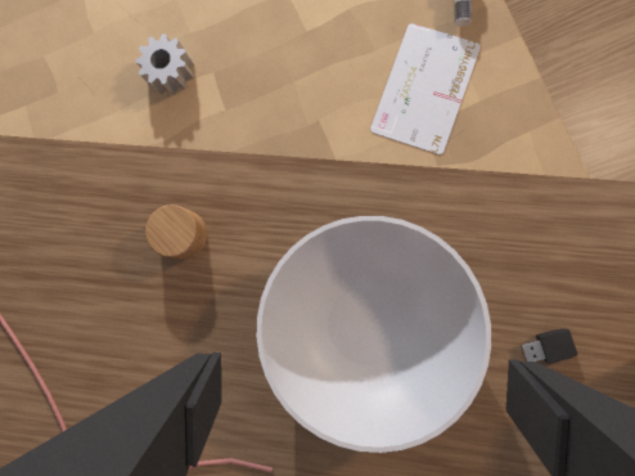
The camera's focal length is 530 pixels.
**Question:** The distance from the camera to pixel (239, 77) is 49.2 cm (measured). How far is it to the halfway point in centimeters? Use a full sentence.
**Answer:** Going by the figure you gave, it's 24.6 cm.

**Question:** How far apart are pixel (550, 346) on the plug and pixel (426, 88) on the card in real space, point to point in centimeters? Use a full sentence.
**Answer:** The 3D distance between pixel (550, 346) on the plug and pixel (426, 88) on the card comes to 24.6 cm.

